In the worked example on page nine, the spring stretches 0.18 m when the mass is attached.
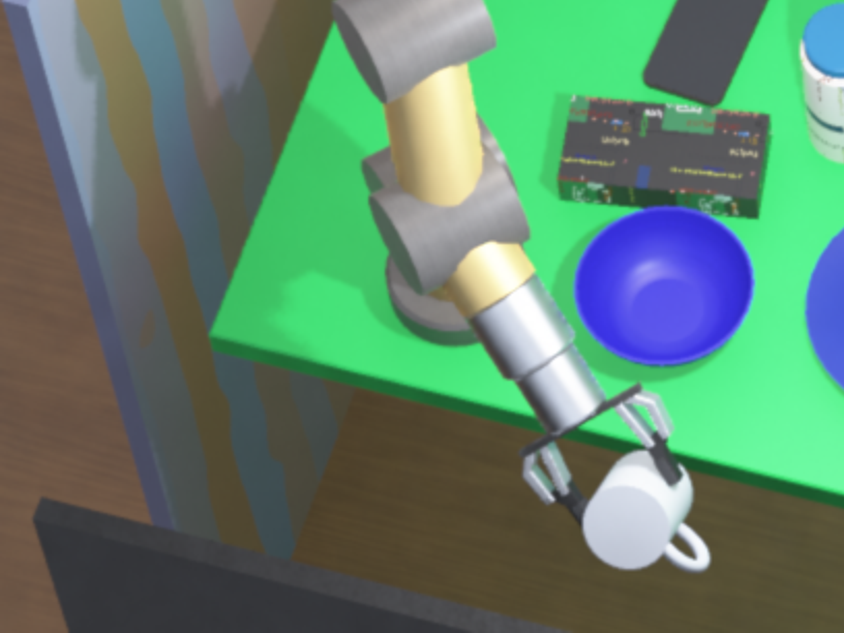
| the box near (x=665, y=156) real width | 0.09 m |
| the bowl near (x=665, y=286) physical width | 0.15 m |
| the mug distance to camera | 5.18 m |
